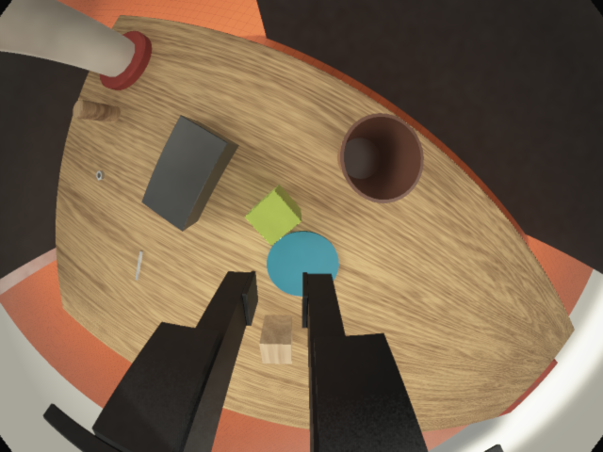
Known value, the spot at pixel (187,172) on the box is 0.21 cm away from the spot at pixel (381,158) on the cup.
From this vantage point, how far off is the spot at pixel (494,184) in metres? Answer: 0.87m.
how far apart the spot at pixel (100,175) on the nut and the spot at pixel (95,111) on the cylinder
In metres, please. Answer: 0.11m.
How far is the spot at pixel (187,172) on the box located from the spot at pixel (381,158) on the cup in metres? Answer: I think there's been a mix-up: it looks like 0.21m, not 0.21 cm.
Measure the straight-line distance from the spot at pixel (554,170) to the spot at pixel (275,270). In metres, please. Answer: 0.89m.
